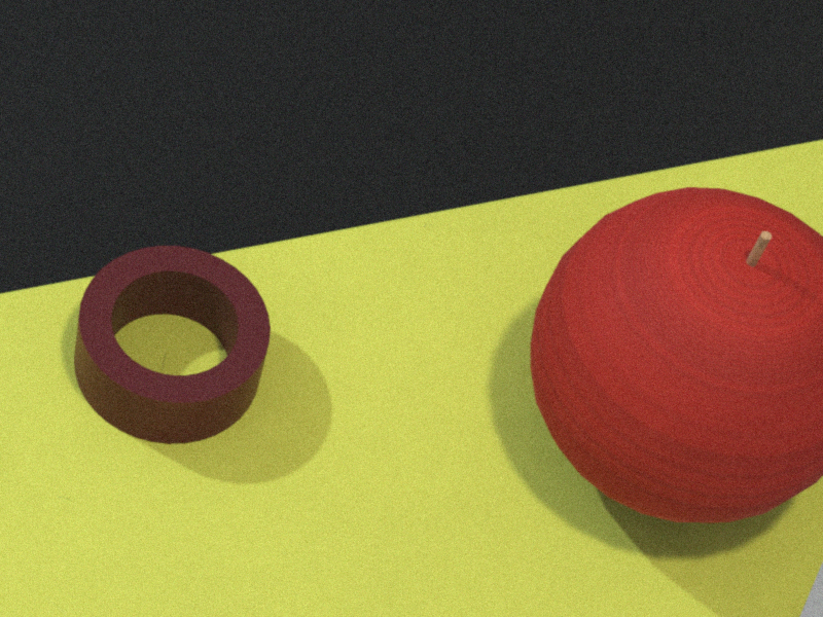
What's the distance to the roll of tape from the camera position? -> 53.2 centimetres
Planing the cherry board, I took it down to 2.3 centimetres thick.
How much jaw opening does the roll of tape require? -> 4.7 centimetres
